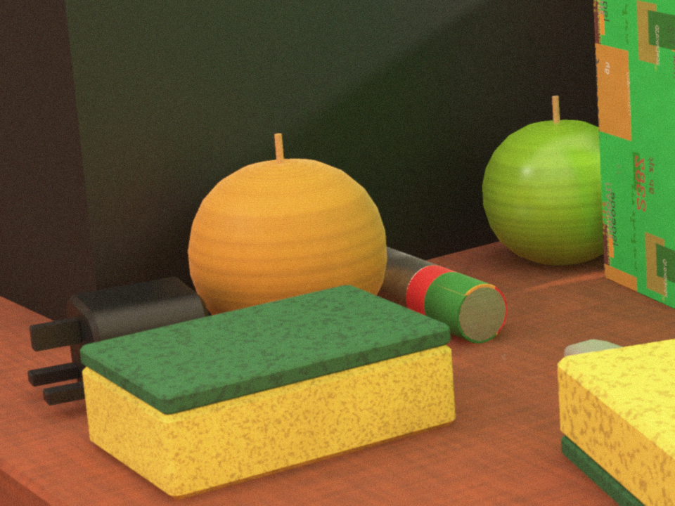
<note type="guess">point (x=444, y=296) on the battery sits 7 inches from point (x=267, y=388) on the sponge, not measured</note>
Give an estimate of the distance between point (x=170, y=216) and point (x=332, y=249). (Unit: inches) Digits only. 3.3
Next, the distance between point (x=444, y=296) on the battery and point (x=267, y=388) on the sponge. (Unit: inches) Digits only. 5.1
